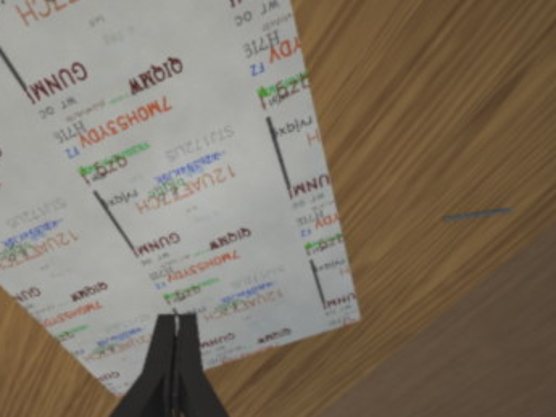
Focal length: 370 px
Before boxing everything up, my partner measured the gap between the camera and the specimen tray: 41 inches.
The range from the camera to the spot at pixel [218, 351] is 10.7 inches.
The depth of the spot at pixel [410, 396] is 67.7 inches.
